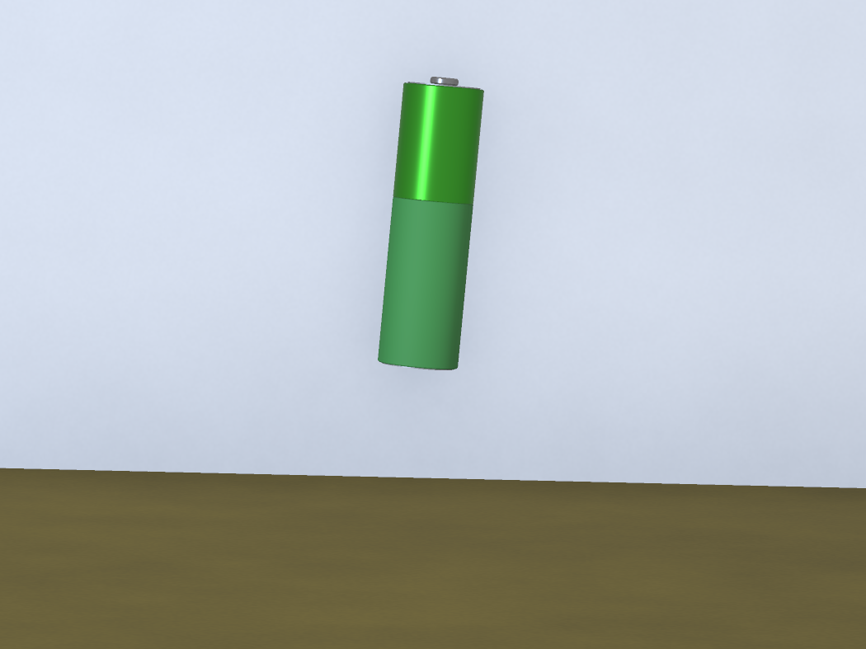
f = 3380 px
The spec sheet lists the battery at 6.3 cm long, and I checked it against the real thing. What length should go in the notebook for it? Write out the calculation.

True span ≈ 6.3 cm (as stated)
Answer: 6.3 cm
